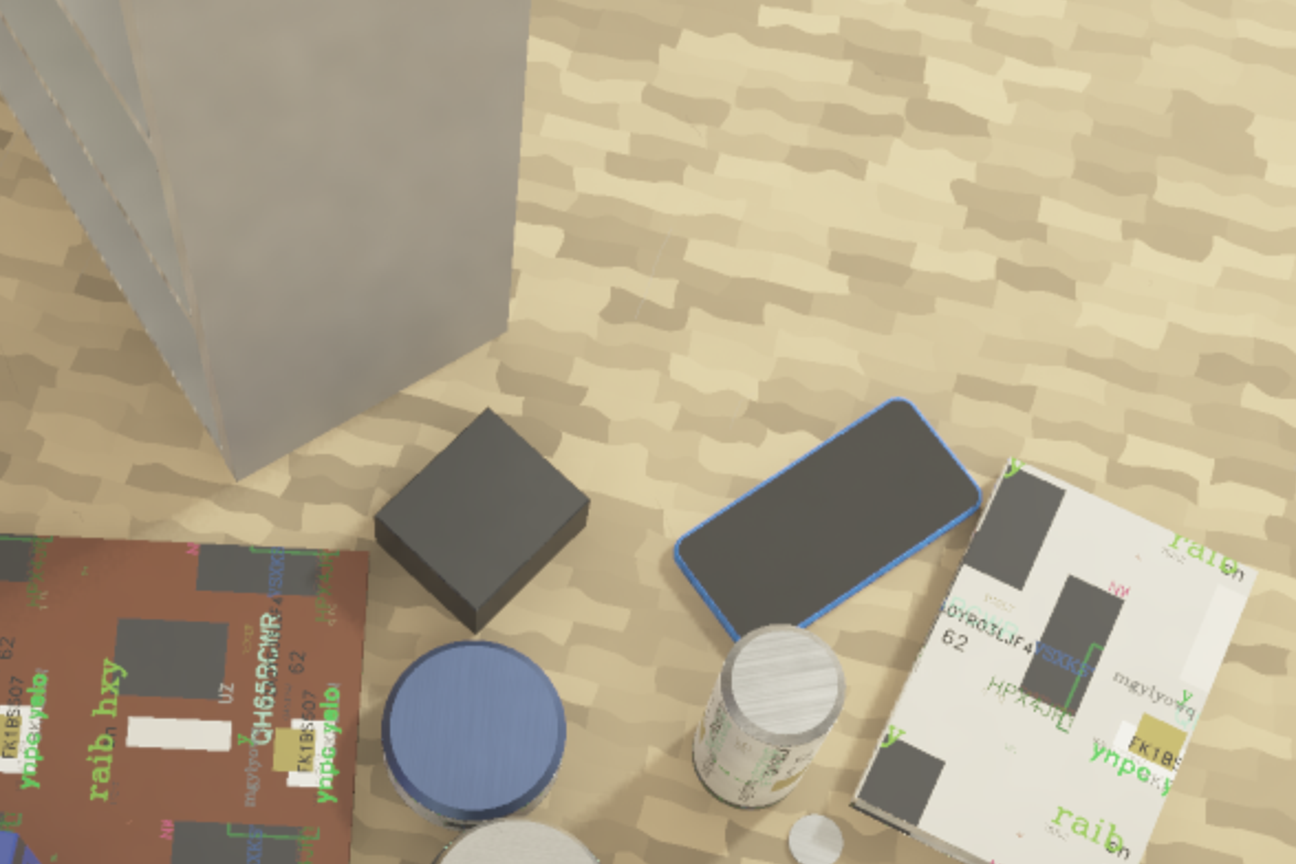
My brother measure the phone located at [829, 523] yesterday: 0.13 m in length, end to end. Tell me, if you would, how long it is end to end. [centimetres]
13 centimeters end to end.

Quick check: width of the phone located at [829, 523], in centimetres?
6.2 centimeters wide.

